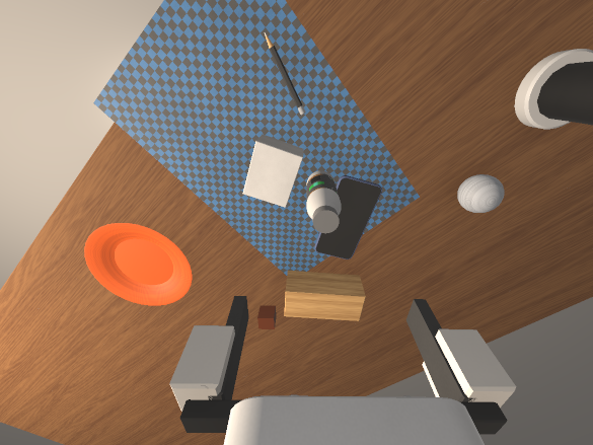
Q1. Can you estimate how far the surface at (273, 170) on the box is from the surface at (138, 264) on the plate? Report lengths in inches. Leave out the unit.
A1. 13.4

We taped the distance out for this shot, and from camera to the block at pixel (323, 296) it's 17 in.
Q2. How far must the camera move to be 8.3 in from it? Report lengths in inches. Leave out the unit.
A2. 8.7

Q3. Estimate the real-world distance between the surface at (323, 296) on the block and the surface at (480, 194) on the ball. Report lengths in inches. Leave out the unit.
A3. 11.1

